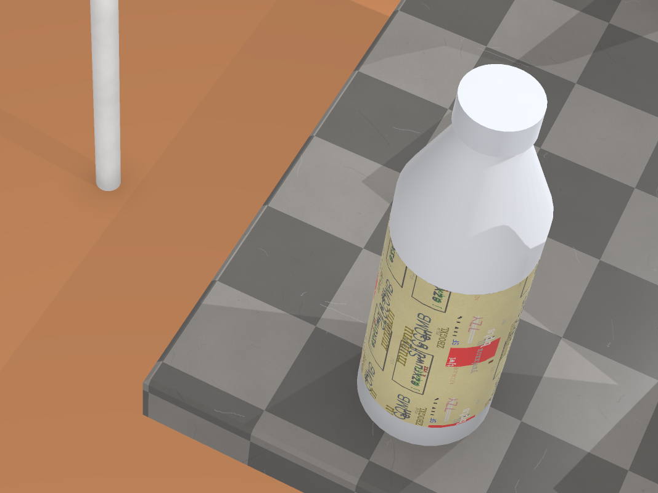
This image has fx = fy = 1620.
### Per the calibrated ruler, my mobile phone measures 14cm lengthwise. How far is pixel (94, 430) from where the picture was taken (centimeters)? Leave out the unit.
164.3

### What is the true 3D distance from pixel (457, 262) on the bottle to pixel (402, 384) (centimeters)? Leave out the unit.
8.7

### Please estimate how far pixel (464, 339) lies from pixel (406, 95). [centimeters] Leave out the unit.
20.9

